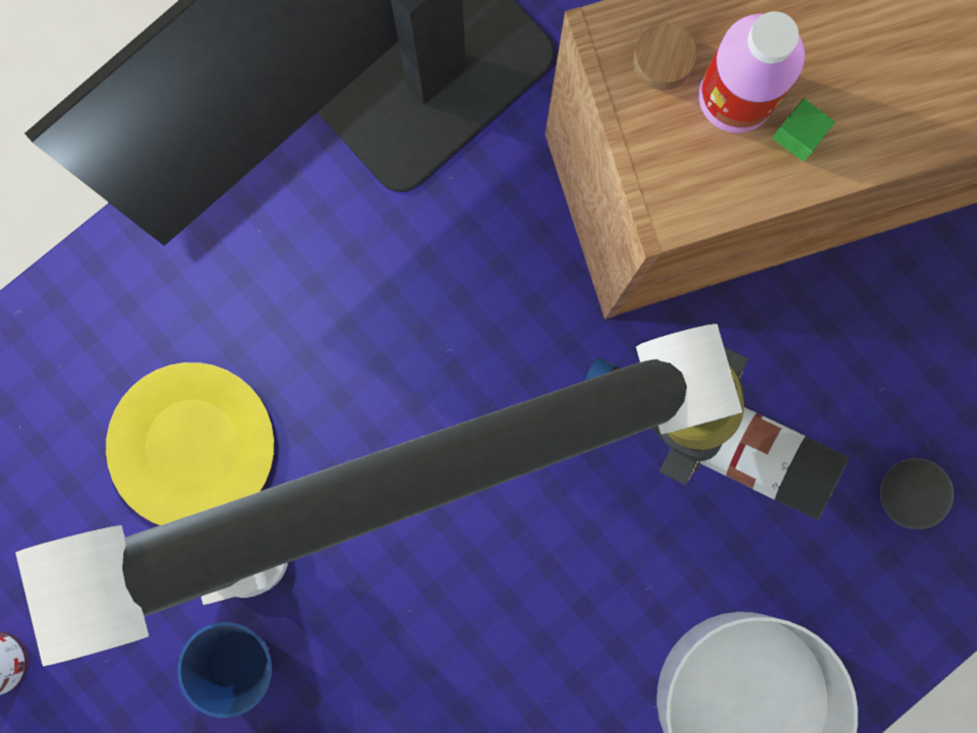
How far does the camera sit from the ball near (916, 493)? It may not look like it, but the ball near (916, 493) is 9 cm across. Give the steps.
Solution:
Actual size: about 9.0 cm (as stated)
Edges: (880, 493), (953, 493)
Size in the image = 953 - 880 = 73 px
Focal length: about 1450 px
Depth = focal length * actual size / size in the image = 1450 * 9.0 / 73 = 178.8 cm
